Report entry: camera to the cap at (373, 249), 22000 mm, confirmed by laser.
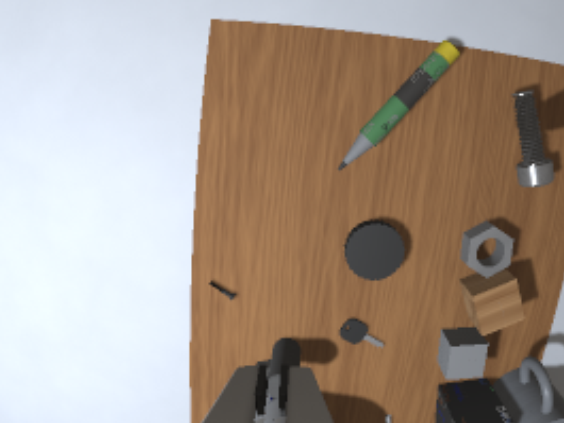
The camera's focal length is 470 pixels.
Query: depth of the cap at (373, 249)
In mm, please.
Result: About 362 mm, going by the photo. Is 22000 mm a typo?
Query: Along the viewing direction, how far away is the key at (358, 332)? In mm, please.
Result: Somewhere near 391 mm.
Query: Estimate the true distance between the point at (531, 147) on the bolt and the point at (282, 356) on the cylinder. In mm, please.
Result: 260 mm or so.
